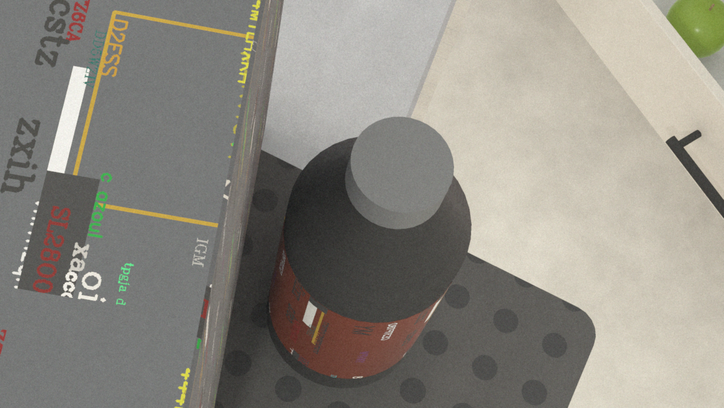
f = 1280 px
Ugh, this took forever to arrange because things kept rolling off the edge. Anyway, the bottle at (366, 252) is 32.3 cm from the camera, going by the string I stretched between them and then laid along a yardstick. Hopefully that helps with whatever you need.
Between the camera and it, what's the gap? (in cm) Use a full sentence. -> In camera coordinates, the bottle at (366, 252) has a depth of 32.3 cm.
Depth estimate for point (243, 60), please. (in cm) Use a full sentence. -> The camera depth at point (243, 60) is 18.7 cm.
